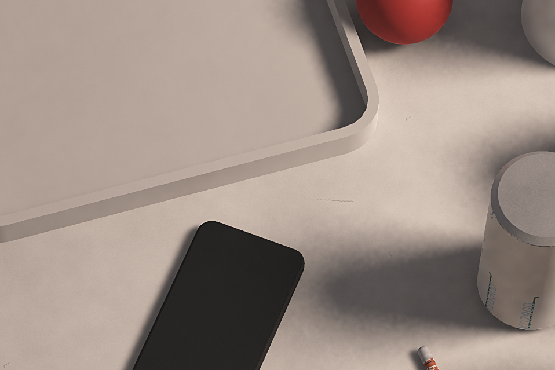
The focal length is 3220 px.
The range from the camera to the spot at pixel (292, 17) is 2.2 metres.
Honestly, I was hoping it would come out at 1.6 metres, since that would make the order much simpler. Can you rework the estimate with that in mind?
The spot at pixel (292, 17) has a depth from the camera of 2.2 metres.
